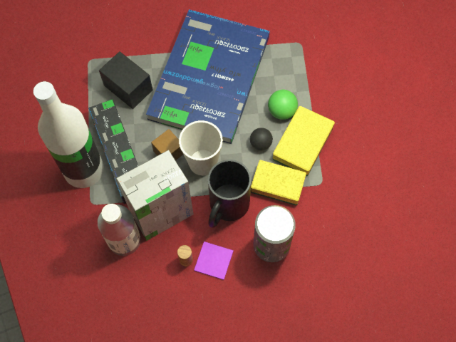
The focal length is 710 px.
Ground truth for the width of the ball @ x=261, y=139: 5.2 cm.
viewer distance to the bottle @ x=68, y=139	145 cm
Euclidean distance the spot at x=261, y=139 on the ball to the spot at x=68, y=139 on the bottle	45.8 cm
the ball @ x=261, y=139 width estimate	5.2 cm
